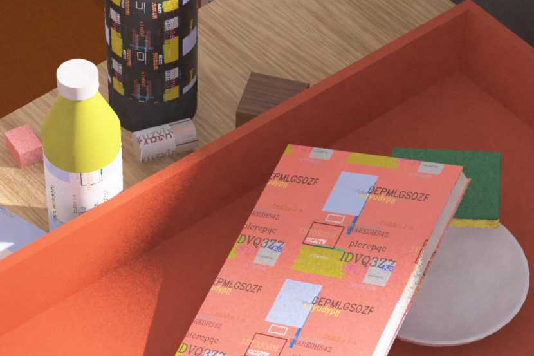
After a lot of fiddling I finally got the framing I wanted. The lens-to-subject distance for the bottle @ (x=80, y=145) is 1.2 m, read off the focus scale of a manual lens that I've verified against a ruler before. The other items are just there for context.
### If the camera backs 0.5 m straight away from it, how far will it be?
1.7 m

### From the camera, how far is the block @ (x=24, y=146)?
1.35 m

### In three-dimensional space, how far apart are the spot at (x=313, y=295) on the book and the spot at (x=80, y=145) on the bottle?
0.19 m

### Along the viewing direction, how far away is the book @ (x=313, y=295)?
1.19 m

